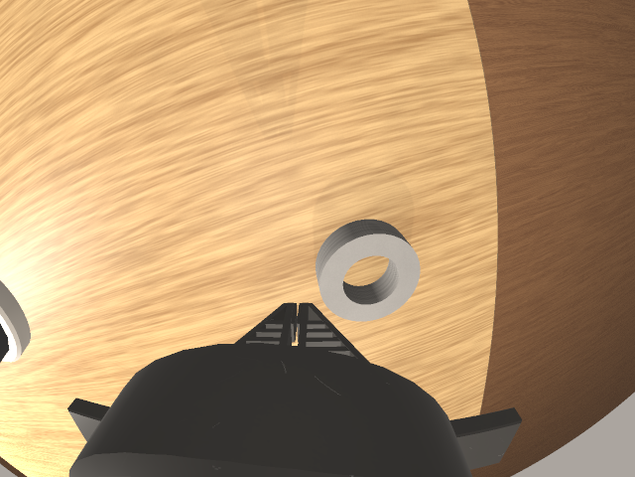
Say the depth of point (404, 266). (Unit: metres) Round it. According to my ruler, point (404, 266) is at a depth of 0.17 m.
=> 0.17 m
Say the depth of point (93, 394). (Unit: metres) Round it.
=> 0.22 m
